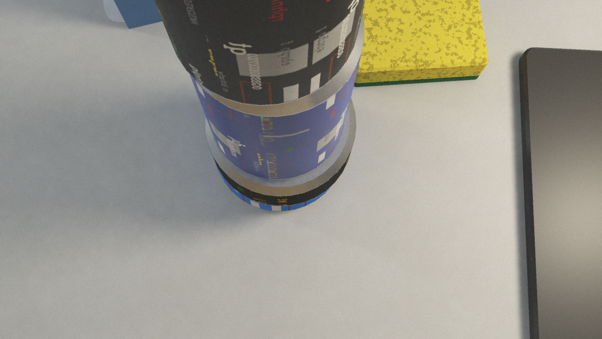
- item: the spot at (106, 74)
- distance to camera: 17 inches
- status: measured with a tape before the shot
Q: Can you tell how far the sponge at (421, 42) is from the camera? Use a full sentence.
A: In camera coordinates, the sponge at (421, 42) has a depth of 16.2 inches.
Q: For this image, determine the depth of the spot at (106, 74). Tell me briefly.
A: The camera depth at the spot at (106, 74) is 17 inches.
